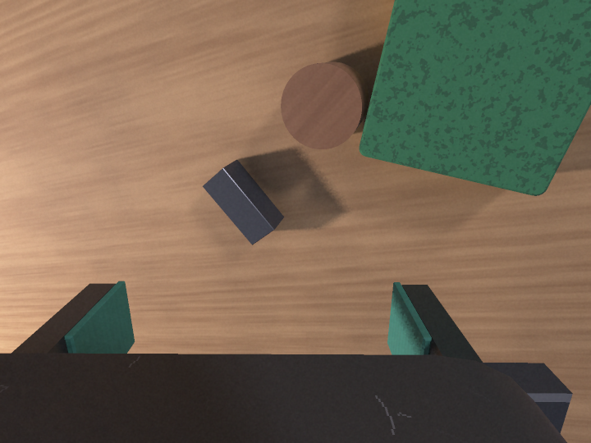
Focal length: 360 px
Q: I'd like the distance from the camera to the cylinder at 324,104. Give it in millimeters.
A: 144 millimeters
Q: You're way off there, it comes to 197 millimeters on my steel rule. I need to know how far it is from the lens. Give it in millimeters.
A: 197 millimeters
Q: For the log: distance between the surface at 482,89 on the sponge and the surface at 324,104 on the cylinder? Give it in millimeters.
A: 78 millimeters
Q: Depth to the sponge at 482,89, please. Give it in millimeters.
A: 173 millimeters
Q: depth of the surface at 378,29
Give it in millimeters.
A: 205 millimeters
